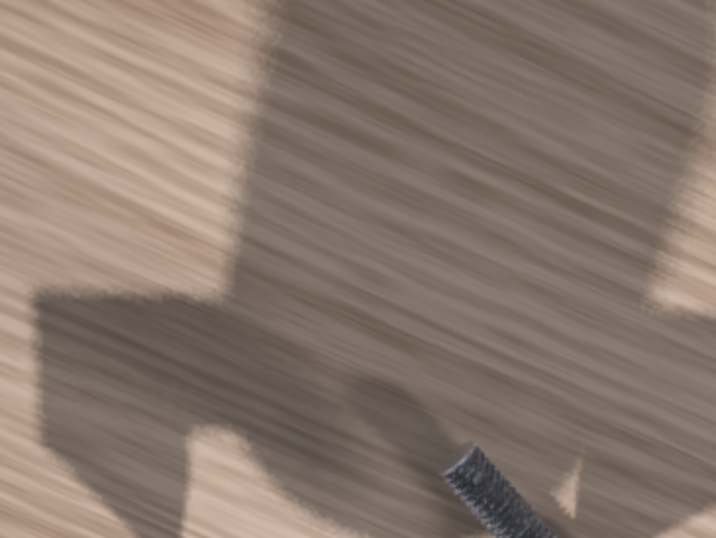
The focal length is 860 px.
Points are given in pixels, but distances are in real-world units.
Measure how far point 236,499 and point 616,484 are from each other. 6.5 centimetres
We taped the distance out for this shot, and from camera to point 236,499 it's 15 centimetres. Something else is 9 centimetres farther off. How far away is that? 24 centimetres
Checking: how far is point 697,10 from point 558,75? 2.4 centimetres
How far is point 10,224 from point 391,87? 6.7 centimetres
